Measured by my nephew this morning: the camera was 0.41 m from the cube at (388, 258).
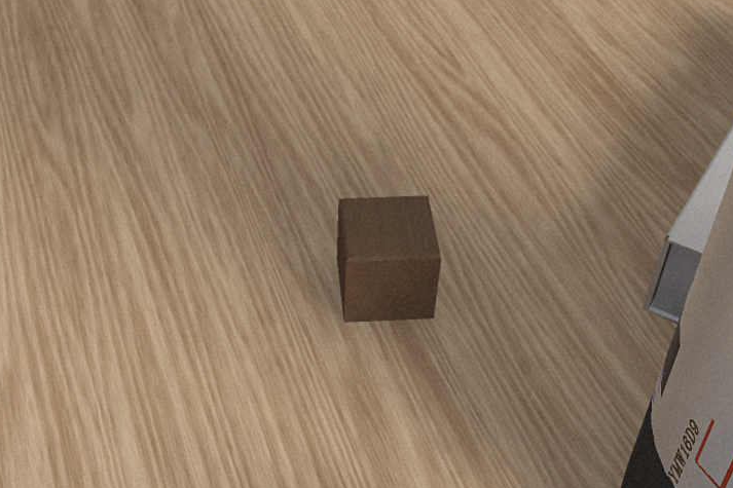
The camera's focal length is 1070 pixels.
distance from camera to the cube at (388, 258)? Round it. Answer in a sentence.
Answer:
It's 0.41 m, as stated.
